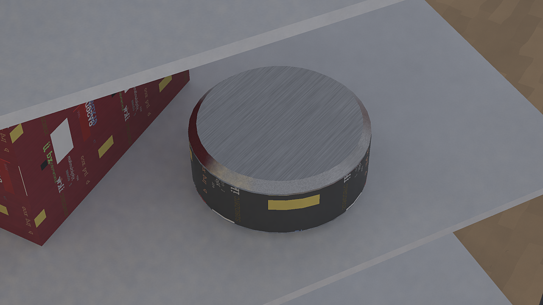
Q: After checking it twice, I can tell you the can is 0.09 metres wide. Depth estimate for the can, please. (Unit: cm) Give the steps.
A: Actual span = 9.0 cm (given)
Edge pixels: (189, 149), (369, 149)
Apparent span = 369 - 189 = 180 px
Focal length: about 940 px
Depth = focal length * actual span / apparent span = 940 * 9.0 / 180 = 47.0 cm
